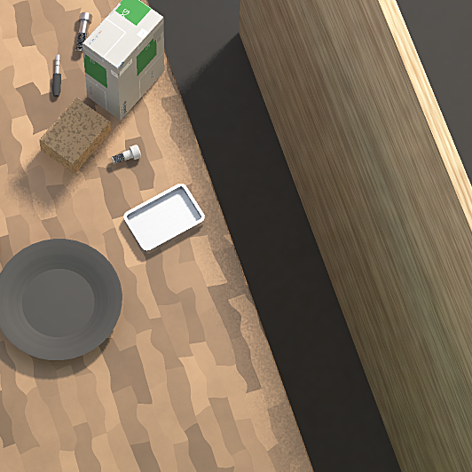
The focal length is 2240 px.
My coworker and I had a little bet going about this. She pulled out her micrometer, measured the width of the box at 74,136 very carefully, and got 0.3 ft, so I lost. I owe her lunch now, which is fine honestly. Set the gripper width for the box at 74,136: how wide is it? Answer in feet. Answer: 0.3 ft.
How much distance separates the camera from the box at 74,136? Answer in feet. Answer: Approximately 10.6 ft.
